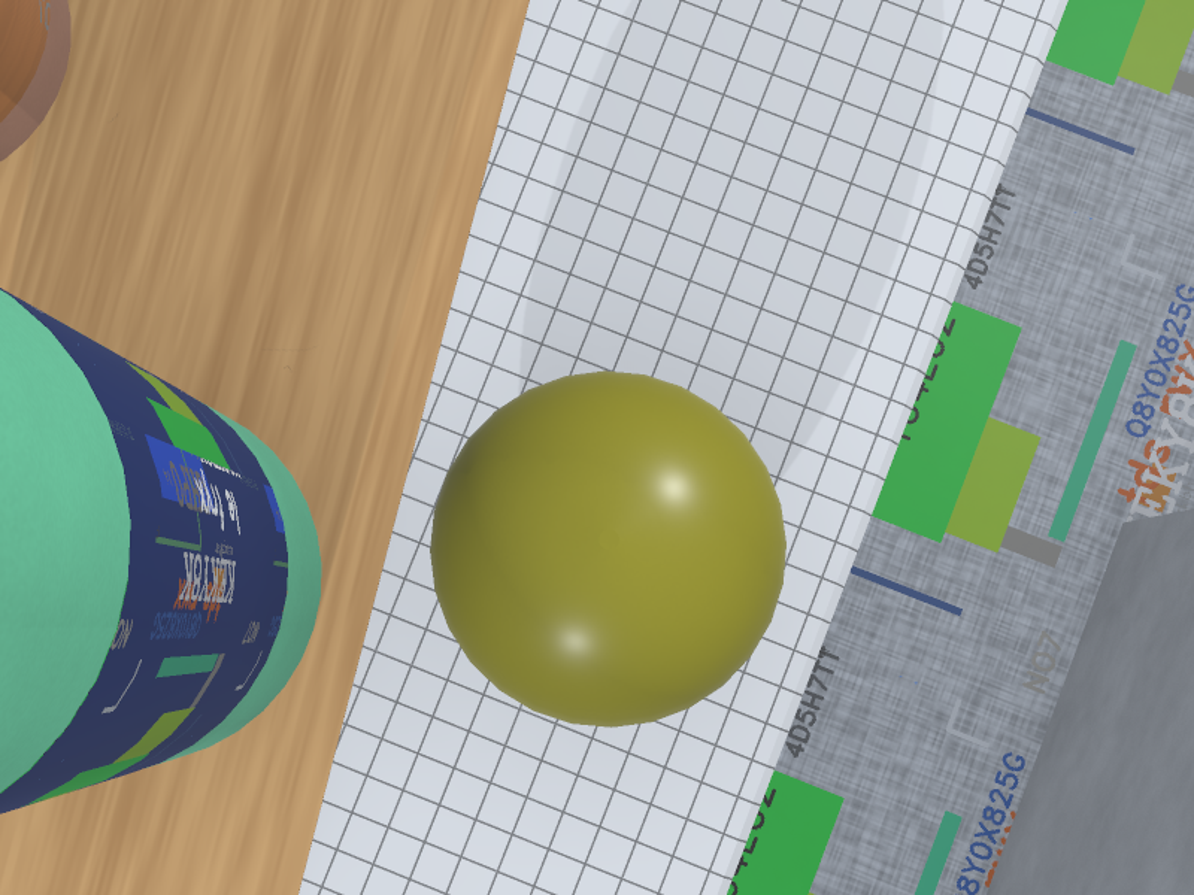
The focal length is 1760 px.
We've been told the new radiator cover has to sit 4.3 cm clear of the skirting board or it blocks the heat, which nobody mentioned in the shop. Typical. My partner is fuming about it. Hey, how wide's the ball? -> 6.4 cm
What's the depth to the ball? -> 30 cm
